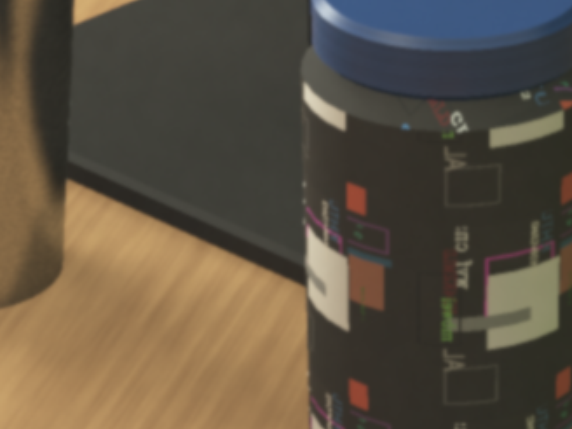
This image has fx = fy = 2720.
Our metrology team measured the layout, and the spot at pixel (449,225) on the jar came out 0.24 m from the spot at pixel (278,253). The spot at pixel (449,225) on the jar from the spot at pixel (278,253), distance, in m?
0.24 m
